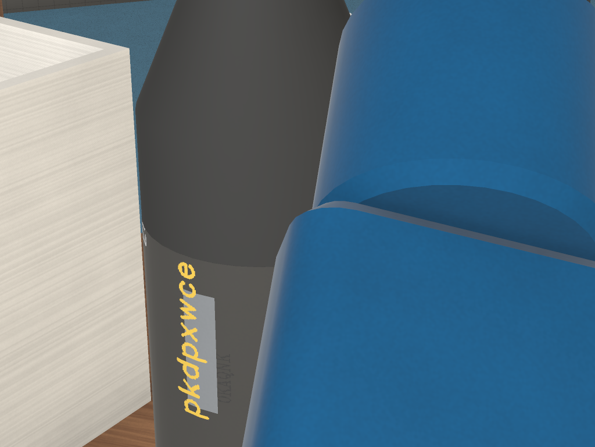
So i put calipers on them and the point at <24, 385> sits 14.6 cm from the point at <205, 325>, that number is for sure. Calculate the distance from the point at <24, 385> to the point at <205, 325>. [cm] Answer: 14.6
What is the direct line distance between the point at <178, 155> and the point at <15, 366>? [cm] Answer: 16.8
